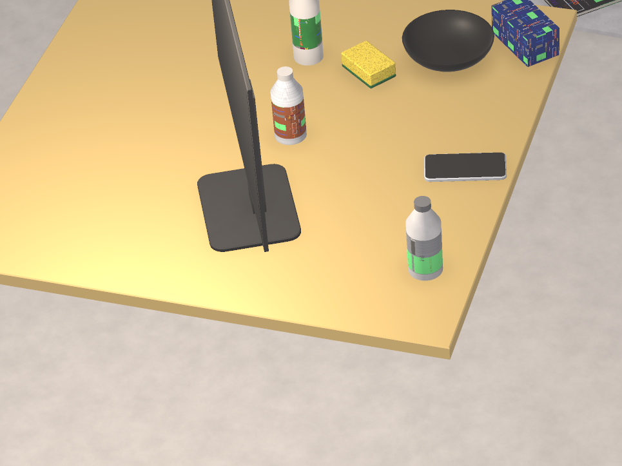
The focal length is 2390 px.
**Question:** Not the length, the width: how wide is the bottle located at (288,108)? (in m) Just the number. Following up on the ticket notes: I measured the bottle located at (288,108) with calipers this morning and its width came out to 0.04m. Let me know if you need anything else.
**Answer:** 0.04

